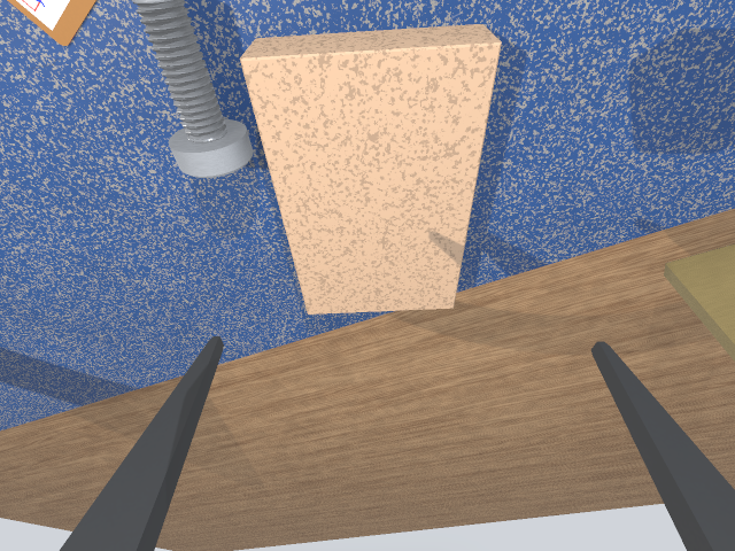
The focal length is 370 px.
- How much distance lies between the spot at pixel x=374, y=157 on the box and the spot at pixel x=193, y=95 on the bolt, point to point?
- My estimate is 9 centimeters.
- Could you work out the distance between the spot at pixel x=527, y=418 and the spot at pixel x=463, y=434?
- Straight line: 36 centimeters.
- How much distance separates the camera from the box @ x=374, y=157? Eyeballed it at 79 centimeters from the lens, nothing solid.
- Roughly 18 centimeters.
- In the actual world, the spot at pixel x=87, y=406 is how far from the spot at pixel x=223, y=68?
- ~216 centimeters
